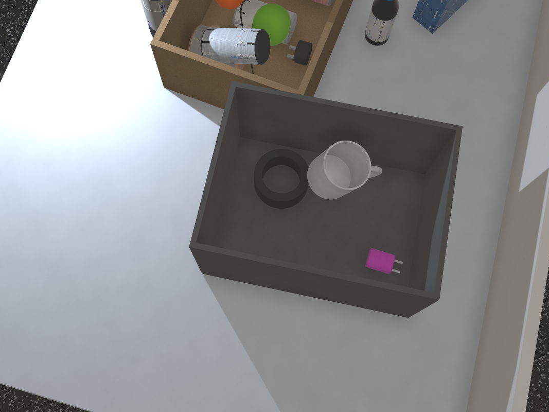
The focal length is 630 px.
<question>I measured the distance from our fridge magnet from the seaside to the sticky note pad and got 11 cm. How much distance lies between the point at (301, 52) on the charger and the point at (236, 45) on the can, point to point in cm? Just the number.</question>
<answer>17.9</answer>
